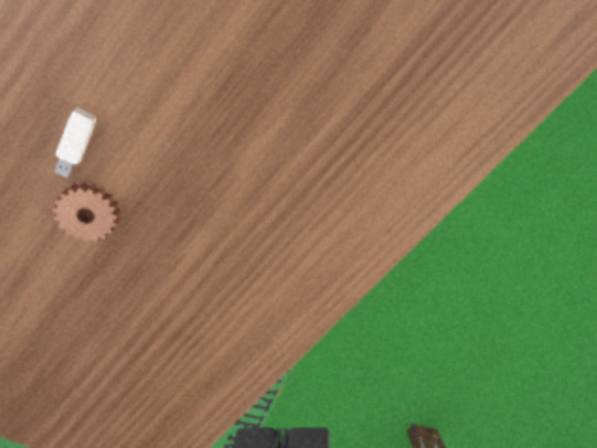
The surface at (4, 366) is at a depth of 16.6 inches.
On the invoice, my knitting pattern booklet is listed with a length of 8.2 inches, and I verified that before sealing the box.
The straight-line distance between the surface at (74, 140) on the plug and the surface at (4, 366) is 8.2 inches.
